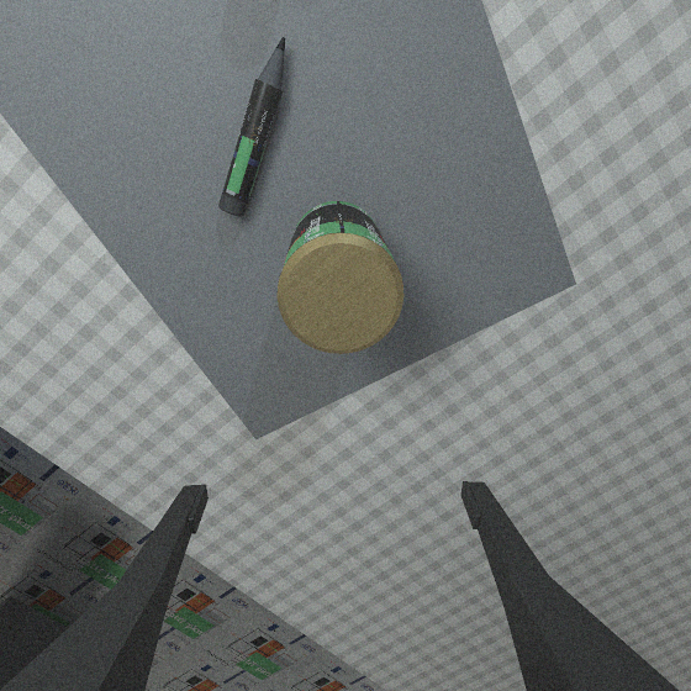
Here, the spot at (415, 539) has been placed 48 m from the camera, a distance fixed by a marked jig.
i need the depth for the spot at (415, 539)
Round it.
About 48 cm, going by the photo. Is 48 m a typo?
